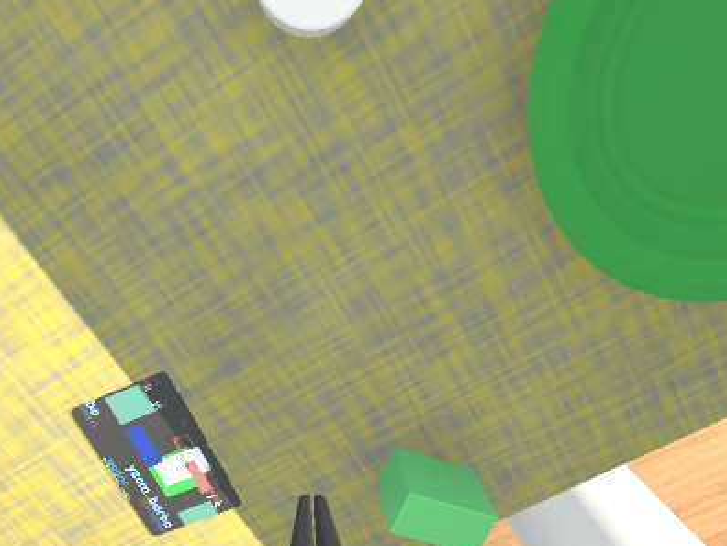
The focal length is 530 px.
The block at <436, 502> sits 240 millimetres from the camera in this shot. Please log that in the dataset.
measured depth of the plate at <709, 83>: 239 millimetres
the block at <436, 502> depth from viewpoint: 240 millimetres
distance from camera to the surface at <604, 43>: 223 millimetres
